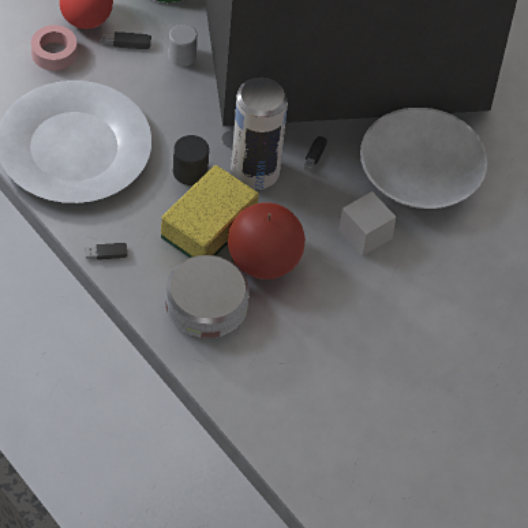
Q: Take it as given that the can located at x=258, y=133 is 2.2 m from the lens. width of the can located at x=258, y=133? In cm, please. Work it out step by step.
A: Distance from the camera: about 220.0 cm (as stated)
Endpoints: (233, 131), (282, 135)
Size in the image = sqrt((282 - 233)^2 + (135 - 131)^2) = 49 px
Focal length: about 2060 px
Real size = distance from the camera * size in the image / focal length = 220.0 * 49 / 2060 = 5.2 cm
